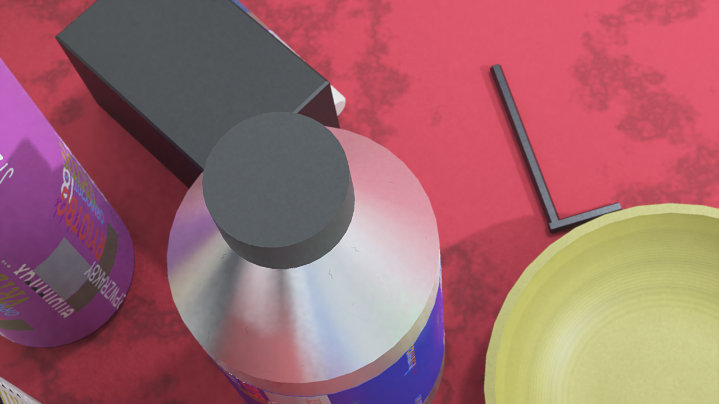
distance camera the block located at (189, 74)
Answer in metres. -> The depth is 0.343 m.
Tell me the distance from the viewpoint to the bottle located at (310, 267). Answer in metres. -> Approximately 0.24 m.
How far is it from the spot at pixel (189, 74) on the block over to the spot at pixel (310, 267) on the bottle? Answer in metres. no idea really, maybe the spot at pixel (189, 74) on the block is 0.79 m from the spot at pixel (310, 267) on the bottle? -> I'd say 0.123 m.
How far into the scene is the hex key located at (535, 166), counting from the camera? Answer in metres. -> Estimated at 0.369 m.
